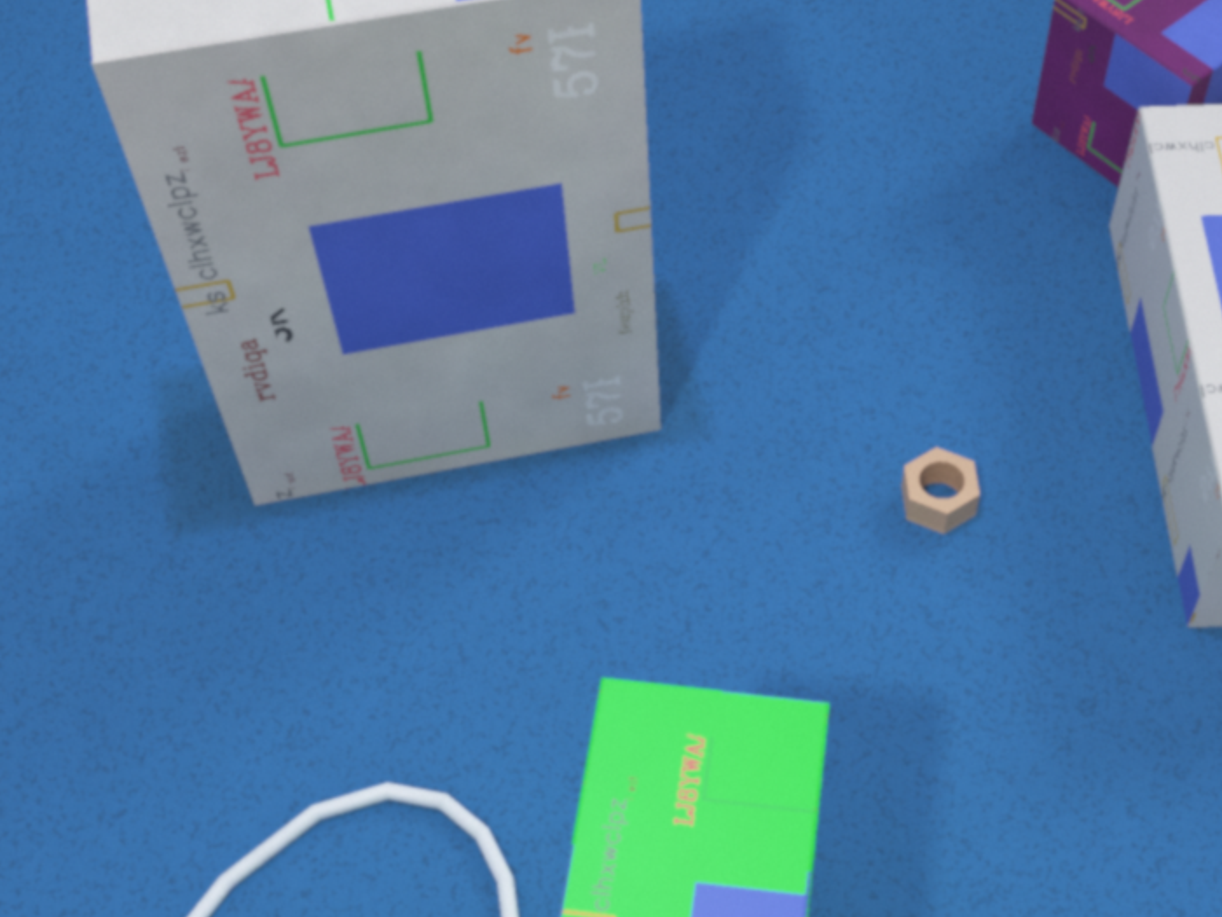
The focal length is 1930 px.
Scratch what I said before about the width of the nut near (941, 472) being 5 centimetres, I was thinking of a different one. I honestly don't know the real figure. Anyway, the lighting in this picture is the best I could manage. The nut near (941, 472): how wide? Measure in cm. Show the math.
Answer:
Distance ~ 70.1 cm
Edges: (902, 476), (976, 504)
Size in pixels = sqrt((976 - 902)**2 + (504 - 476)**2) = 79 px
Real size = distance * size in pixels / focal length = 70.1 * 79 / 1930 = 2.9 cm
